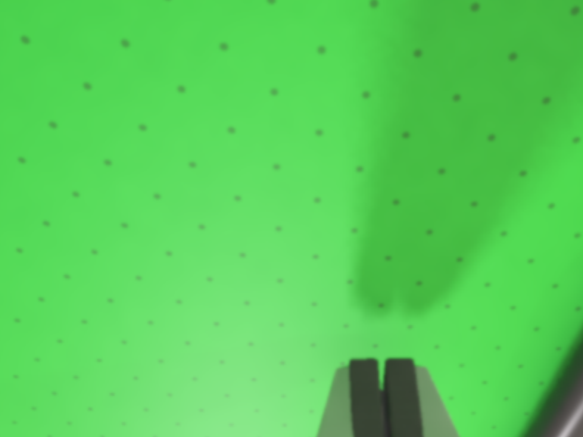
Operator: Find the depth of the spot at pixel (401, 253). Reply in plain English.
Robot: The spot at pixel (401, 253) is at a depth of 0.105 m.
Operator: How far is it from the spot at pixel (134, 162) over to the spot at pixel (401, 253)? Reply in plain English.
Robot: Between the spot at pixel (134, 162) and the spot at pixel (401, 253), the distance is 0.047 m.
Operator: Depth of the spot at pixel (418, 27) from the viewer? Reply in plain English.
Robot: The range from the camera to the spot at pixel (418, 27) is 0.079 m.
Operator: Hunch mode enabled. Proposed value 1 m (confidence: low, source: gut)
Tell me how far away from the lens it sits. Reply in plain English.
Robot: Seen from the camera, the spot at pixel (418, 27) lies at a depth of 0.079 m.
